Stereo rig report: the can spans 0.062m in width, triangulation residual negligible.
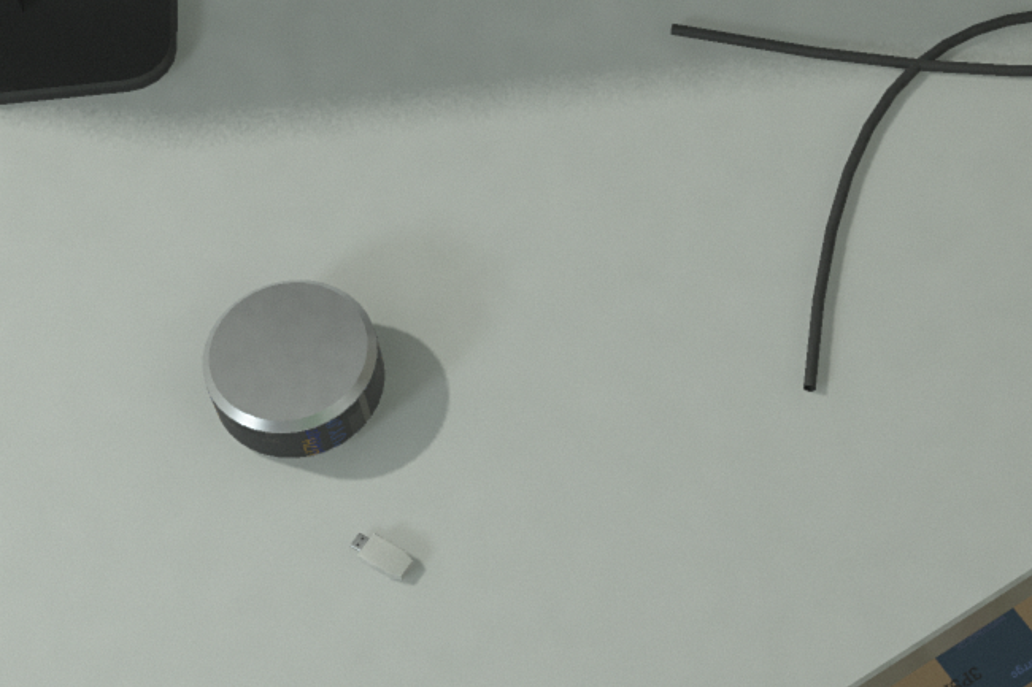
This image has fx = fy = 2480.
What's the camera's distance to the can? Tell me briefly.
The range from the camera to the can is 0.889m.
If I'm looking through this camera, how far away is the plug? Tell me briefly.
The depth of the plug is 0.87m.
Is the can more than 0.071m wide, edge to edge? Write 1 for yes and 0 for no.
0
